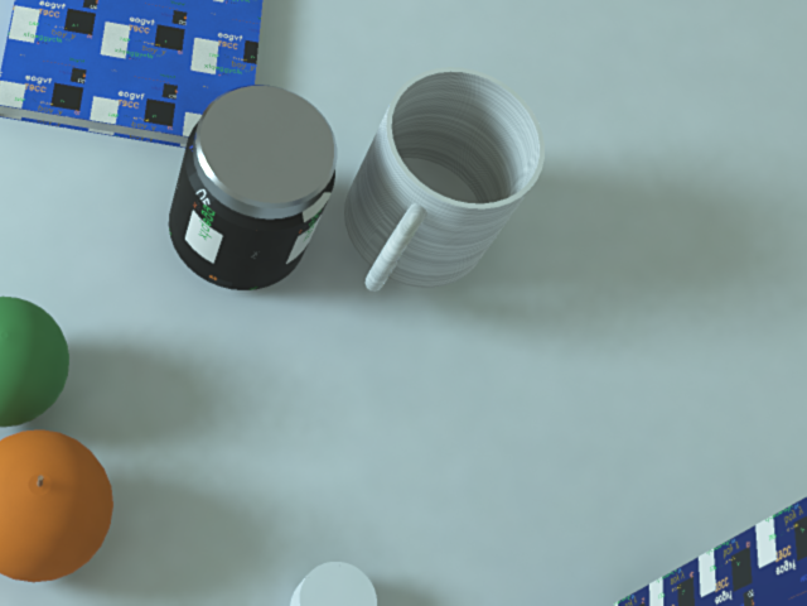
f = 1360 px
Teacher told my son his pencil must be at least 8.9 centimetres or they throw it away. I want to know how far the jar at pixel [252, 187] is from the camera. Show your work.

True span ≈ 7.8 cm
Edge pixels: (180, 169), (324, 205)
Span in the image = √((324 - 180)² + (205 - 169)²) = 148 px
Depth = focal length · true span / span in the image = 1360 · 7.8 / 148 = 71.7 cm
